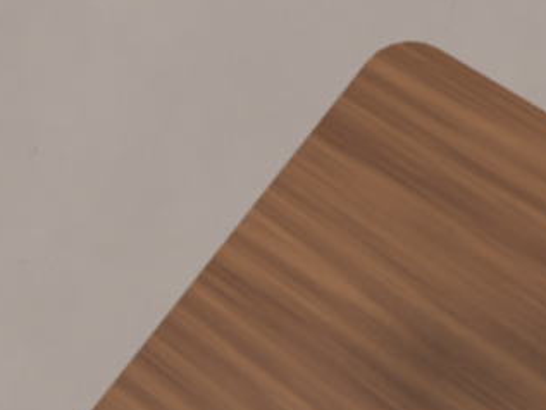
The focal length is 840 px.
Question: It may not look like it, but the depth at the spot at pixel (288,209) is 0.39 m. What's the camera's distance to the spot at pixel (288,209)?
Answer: 0.39 m.

